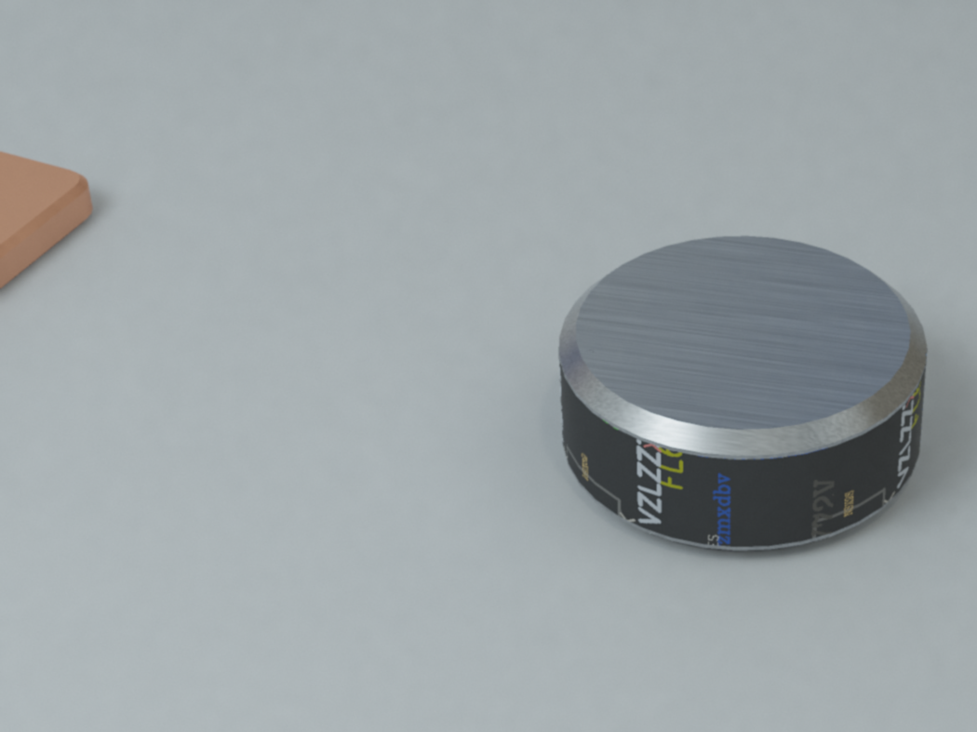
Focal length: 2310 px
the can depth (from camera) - 512 mm
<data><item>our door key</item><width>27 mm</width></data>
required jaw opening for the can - 82 mm
